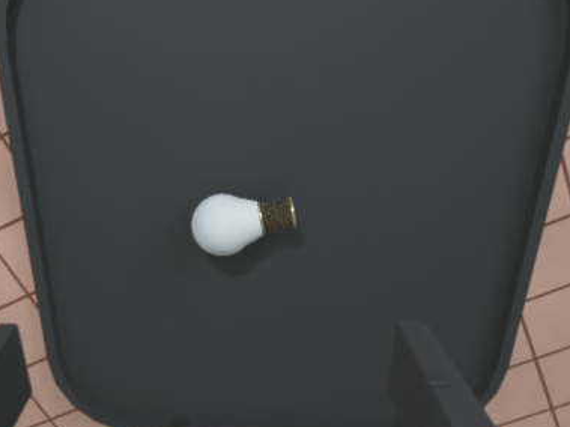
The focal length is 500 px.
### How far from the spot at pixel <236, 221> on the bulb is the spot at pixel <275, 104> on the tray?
Roughly 6 centimetres.

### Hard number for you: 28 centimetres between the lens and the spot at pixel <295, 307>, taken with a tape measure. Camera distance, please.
28 centimetres.

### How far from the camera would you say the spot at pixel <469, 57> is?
Roughly 23.7 centimetres.

